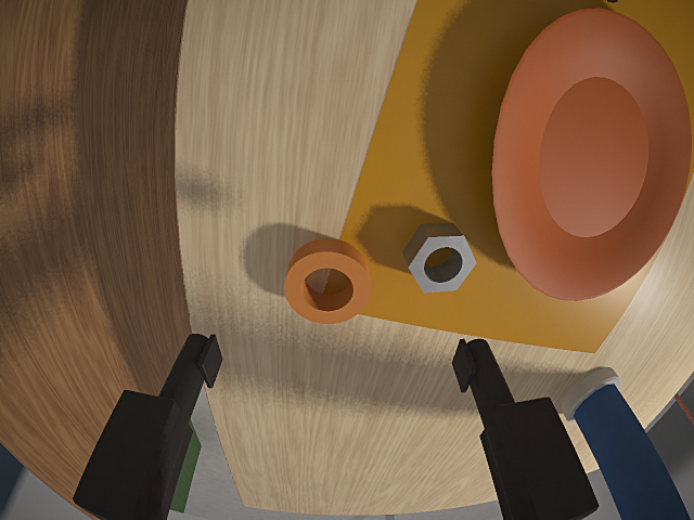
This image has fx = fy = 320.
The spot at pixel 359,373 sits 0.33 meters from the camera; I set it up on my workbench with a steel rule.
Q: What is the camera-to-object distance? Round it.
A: 0.33 meters
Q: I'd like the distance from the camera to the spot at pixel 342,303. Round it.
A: 0.26 meters
